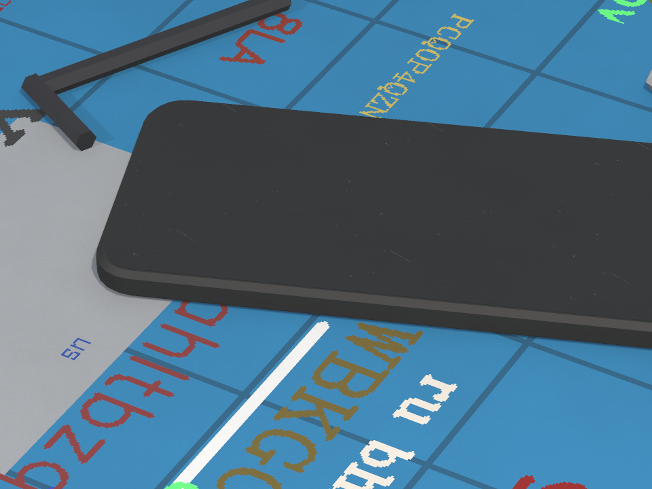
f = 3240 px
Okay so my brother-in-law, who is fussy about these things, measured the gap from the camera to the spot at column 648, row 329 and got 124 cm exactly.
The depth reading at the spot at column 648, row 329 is 124 cm.
